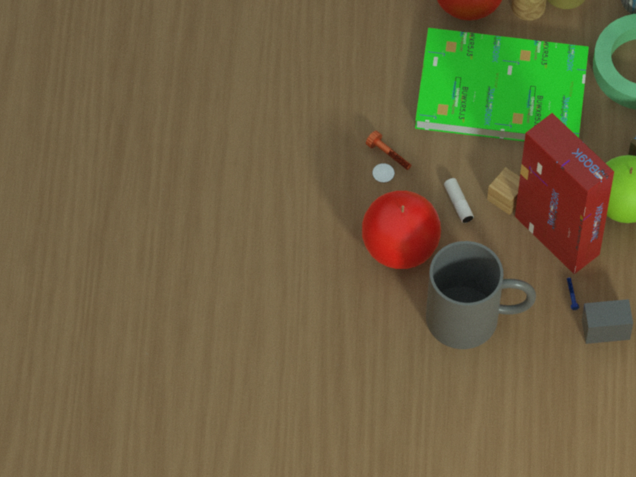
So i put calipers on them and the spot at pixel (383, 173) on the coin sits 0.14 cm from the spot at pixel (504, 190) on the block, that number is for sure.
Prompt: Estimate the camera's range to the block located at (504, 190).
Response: 3.48 m

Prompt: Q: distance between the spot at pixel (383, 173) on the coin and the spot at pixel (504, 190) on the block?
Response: That 0.14 cm doesn't fit this picture. I'd estimate 0.14 m.

